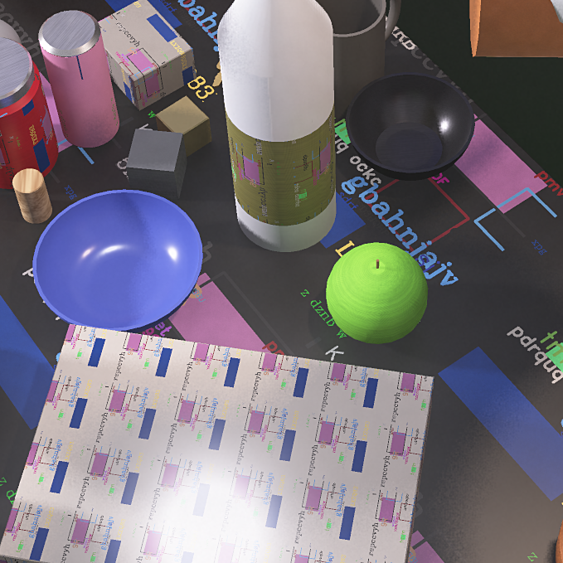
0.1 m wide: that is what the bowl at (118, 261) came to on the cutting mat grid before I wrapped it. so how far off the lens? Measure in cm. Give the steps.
Real span = 10.0 cm, as given
Edges: (35, 247), (199, 271)
Span in the image = √((199 - 35)² + (271 - 247)²) = 166 px
Focal length ≈ 1510 px
Distance from the camera = focal length · real span / span in the image = 1510 · 10.0 / 166 = 91.0 cm
